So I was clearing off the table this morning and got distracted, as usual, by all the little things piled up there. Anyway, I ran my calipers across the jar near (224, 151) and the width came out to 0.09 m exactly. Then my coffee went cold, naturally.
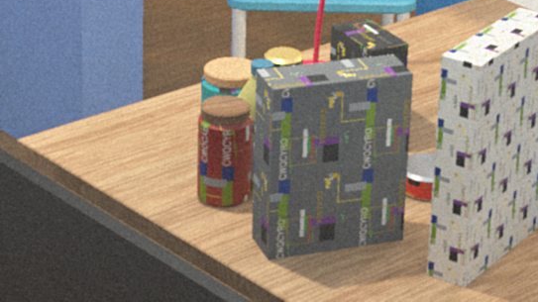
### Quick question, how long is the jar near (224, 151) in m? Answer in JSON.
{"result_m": 0.19}

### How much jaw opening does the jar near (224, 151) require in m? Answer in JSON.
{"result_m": 0.09}

